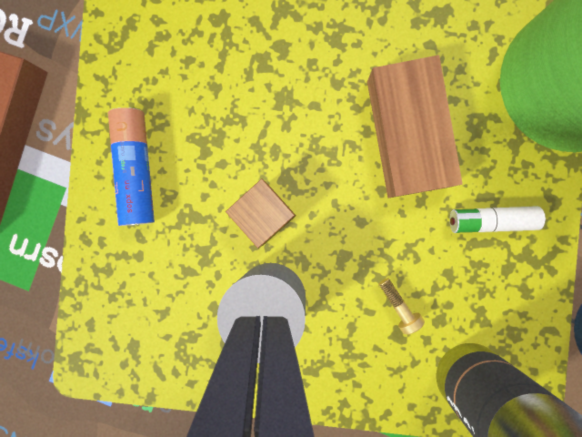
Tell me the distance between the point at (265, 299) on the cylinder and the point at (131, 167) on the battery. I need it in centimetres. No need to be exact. 11
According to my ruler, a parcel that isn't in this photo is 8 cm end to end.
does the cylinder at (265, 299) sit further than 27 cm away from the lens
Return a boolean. False
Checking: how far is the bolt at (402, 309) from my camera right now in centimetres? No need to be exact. 22
